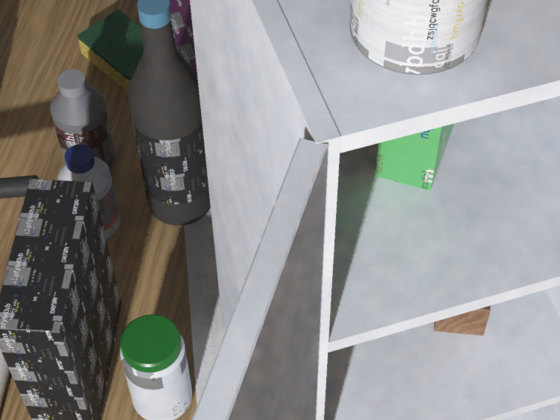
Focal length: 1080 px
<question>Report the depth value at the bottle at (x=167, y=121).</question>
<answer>Roughly 42.7 inches.</answer>
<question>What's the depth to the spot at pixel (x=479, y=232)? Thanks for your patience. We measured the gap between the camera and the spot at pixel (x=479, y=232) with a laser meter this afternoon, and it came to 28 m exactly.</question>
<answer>It looks closer to 28.4 inches, so I'd double-check that 28 m.</answer>
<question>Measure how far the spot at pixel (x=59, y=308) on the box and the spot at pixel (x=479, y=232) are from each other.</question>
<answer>Roughly 15 inches.</answer>
